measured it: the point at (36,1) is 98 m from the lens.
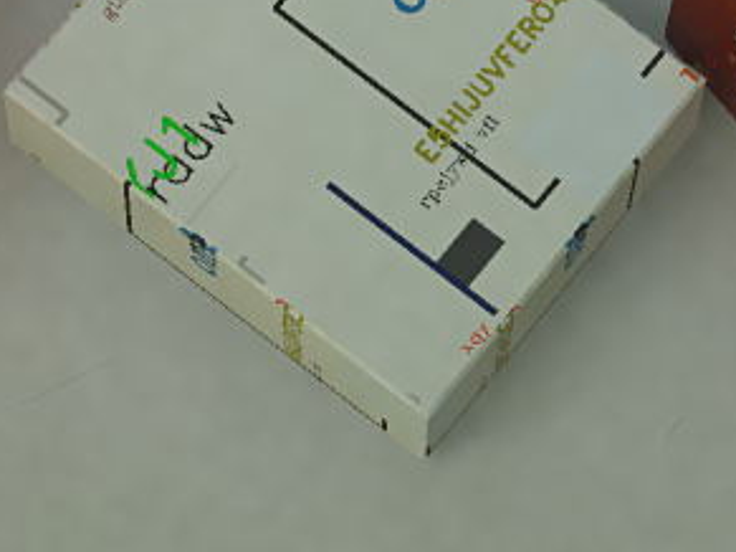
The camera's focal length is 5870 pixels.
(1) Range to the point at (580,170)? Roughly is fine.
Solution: Looks like 95 cm.
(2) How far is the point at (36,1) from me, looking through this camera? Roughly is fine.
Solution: About 98 cm, going by the photo. Is 98 m a typo?
